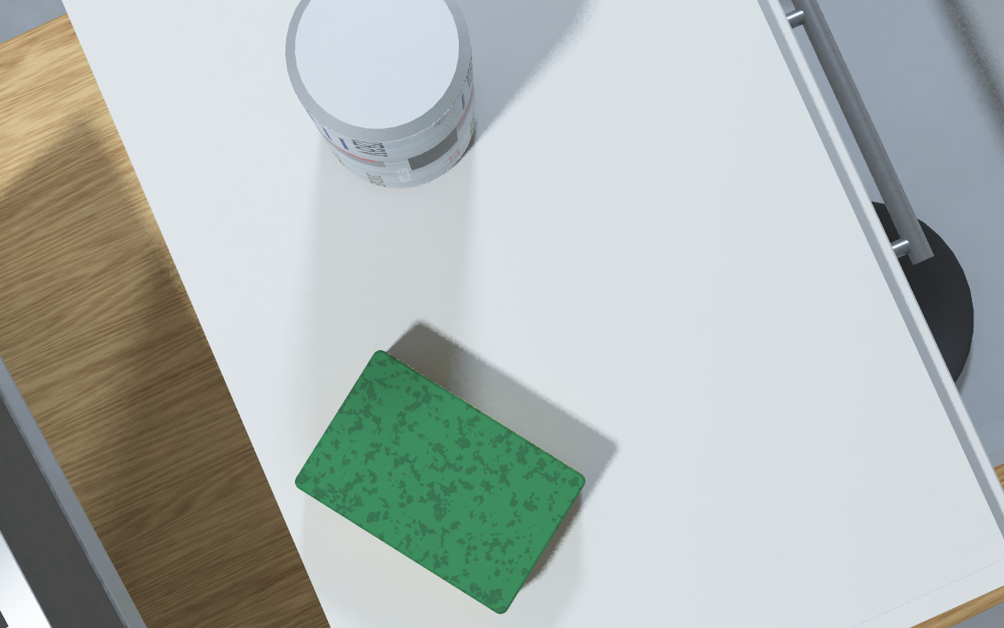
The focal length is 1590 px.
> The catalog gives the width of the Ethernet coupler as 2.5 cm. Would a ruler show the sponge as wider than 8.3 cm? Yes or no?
No
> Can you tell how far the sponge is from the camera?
About 63.7 cm
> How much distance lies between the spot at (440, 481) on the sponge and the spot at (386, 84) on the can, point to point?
About 16.7 cm
